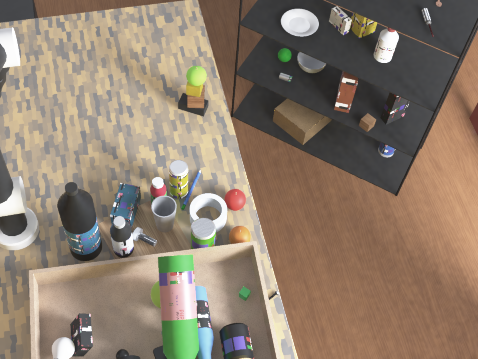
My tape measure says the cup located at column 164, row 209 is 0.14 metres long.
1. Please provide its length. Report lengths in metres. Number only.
0.14
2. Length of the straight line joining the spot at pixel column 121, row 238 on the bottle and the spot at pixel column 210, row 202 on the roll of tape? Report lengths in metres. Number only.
0.4
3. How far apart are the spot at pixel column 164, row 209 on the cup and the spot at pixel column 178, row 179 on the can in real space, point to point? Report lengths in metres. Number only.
0.13
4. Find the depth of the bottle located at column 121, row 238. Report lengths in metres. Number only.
2.58
